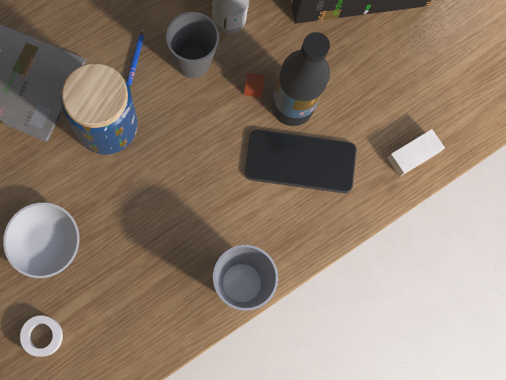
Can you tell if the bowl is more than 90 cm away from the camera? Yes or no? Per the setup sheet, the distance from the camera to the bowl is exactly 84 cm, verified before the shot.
no
